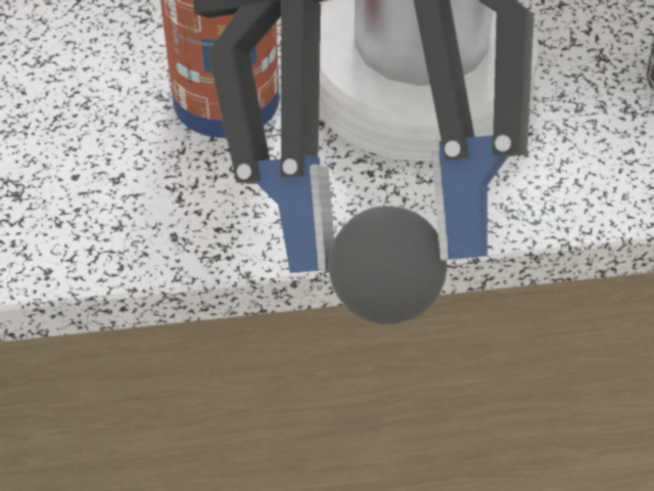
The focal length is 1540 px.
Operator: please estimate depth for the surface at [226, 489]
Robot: Approx. 1759 millimeters.
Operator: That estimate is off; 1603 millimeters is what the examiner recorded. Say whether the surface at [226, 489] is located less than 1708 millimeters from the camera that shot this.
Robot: Yes.
